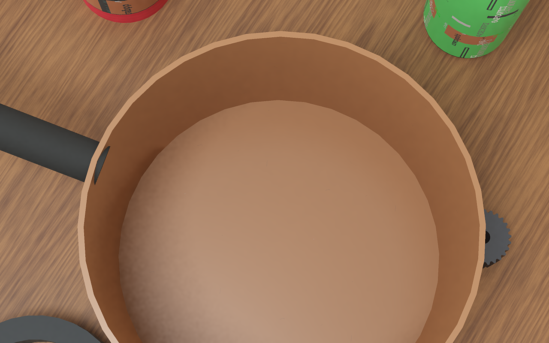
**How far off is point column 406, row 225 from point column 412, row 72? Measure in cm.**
About 9.6 centimeters, straight-line.

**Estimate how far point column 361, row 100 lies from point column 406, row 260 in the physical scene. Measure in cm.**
Close to 9.9 centimeters.

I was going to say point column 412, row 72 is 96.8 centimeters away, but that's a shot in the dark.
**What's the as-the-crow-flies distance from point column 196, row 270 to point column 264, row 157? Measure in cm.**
That's roughly 7.8 centimeters.

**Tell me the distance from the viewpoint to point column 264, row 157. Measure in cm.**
I'd say 67.2 centimeters.

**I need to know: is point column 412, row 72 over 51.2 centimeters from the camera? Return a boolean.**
True

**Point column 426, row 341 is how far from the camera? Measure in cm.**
About 60.9 centimeters.

